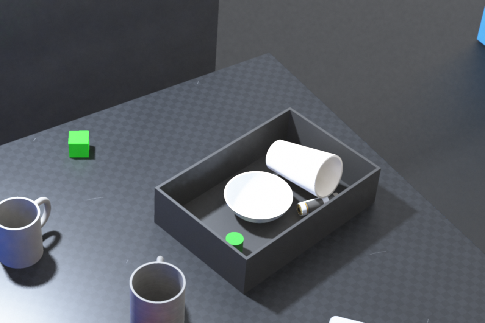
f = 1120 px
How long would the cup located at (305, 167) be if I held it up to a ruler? 12 centimetres
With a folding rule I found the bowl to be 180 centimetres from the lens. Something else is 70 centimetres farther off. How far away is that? 250 centimetres
